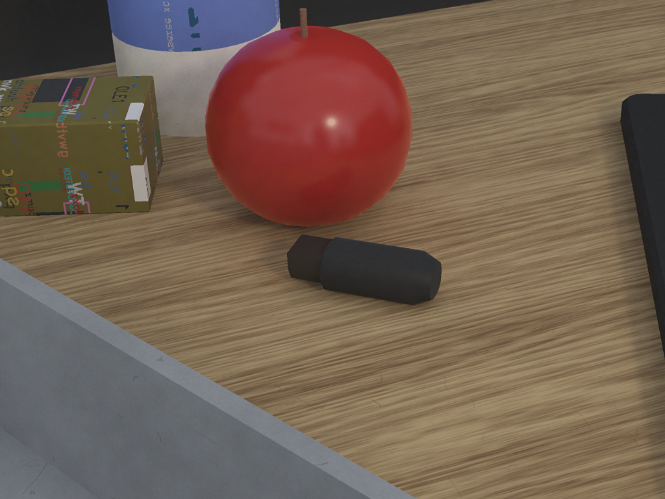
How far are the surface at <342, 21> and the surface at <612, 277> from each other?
About 13.8in.
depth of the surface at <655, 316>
About 16.1in.
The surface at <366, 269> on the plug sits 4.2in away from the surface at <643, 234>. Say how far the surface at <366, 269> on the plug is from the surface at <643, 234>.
4.2in.
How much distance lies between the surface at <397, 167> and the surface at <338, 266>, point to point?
About 2in.
